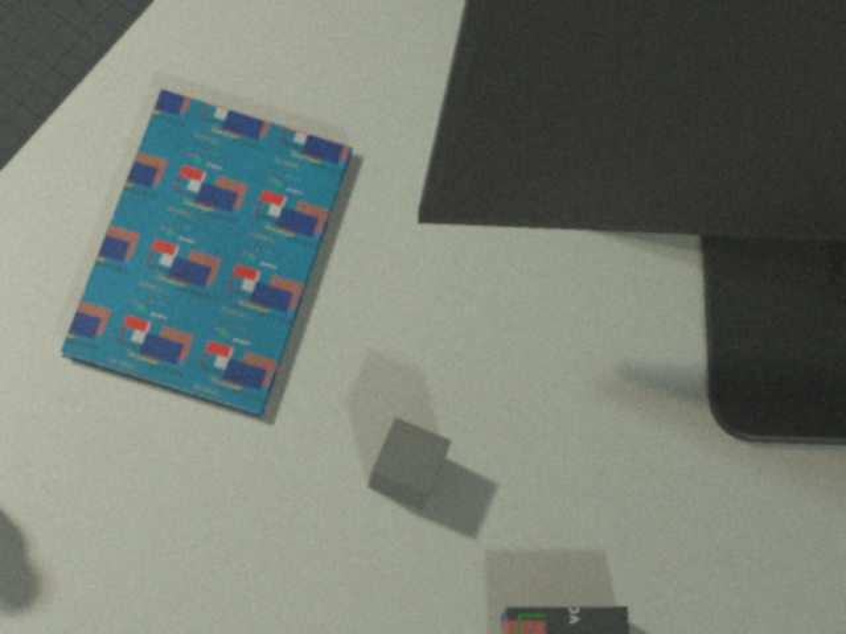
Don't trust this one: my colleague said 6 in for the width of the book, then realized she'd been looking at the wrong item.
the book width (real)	5 in.
